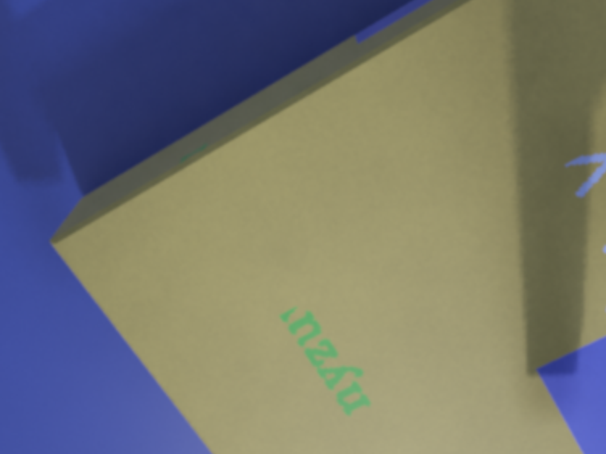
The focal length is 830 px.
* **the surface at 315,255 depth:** 13 cm
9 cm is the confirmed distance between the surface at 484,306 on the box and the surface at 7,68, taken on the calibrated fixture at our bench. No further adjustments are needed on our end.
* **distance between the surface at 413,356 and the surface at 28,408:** 8 cm
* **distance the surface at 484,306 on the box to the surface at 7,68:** 9 cm
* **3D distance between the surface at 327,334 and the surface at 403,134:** 4 cm
